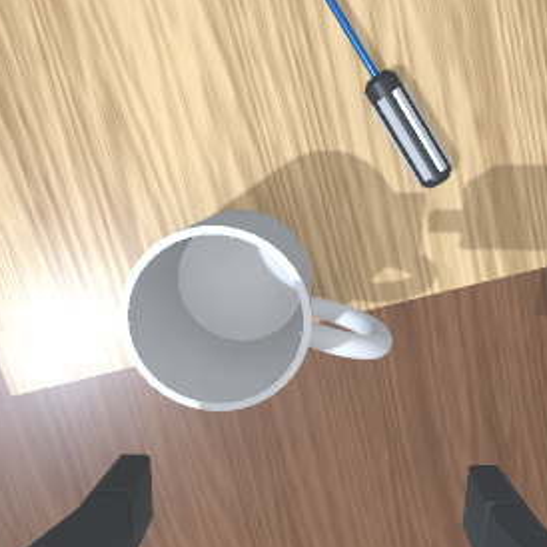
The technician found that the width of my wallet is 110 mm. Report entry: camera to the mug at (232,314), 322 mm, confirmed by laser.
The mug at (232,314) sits 322 mm from the camera.
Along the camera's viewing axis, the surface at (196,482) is 352 mm out.
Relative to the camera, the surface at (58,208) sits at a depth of 322 mm.
